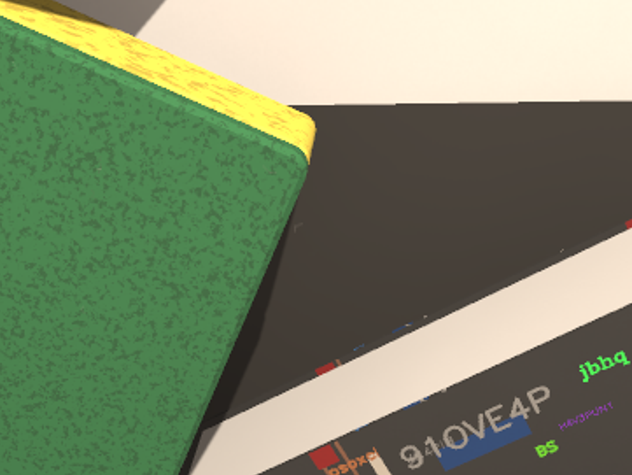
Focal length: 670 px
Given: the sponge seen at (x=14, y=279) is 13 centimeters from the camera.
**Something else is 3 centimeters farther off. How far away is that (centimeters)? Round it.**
16 centimeters

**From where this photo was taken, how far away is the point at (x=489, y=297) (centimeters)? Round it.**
~17 centimeters

